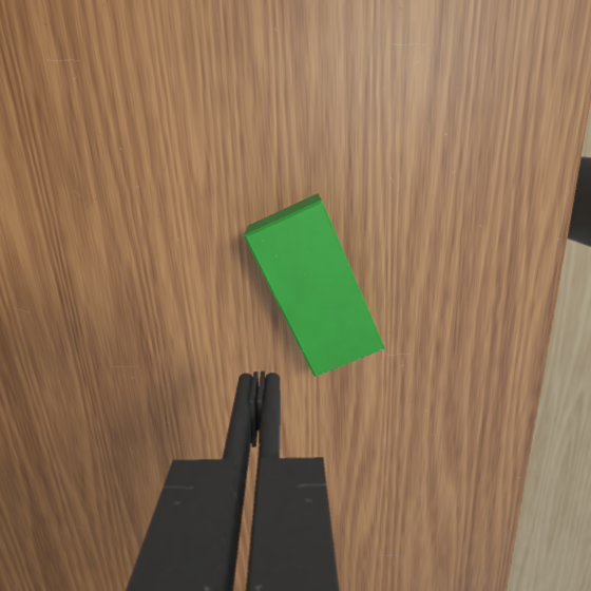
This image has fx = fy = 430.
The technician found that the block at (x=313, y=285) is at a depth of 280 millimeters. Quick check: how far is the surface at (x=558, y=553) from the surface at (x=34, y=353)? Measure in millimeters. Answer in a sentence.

It comes to 2061 millimeters.

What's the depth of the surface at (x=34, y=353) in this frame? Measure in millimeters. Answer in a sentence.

The camera is 336 millimeters from the surface at (x=34, y=353).

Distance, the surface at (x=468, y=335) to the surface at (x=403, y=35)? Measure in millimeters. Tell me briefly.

Straight line: 213 millimeters.

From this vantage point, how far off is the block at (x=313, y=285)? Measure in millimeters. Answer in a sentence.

It's 280 millimeters.

